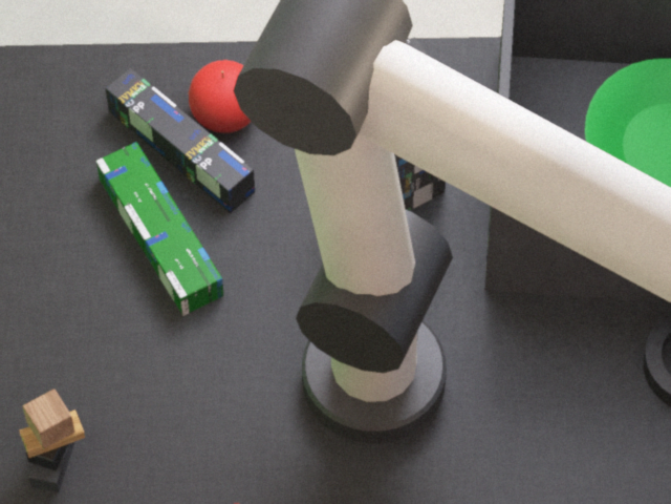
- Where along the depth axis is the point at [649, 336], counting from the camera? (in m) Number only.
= 2.41
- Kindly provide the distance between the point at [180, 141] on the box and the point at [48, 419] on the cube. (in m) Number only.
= 0.37
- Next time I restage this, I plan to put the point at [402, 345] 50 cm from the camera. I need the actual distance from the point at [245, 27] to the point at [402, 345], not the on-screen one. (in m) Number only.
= 1.66
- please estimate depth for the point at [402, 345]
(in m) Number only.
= 2.21
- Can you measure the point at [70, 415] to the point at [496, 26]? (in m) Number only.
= 1.66
